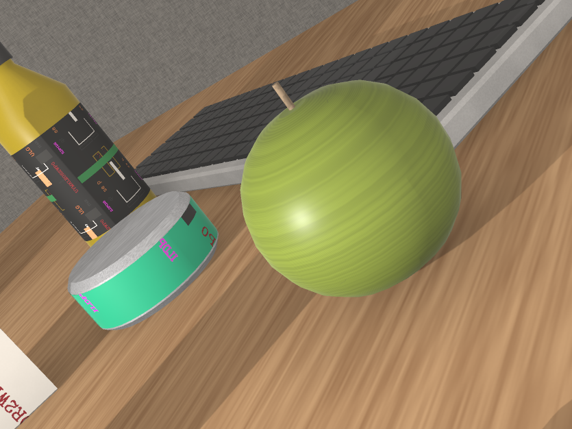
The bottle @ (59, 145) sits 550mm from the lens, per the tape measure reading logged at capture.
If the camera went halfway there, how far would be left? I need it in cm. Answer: That comes to 27.5 centimeters.
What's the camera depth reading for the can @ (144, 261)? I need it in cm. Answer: Depth: 39.7 centimeters.
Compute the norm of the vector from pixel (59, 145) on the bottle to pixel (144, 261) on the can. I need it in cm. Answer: Straight line: 19.1 centimeters.
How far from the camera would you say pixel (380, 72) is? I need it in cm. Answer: 45.6 centimeters.
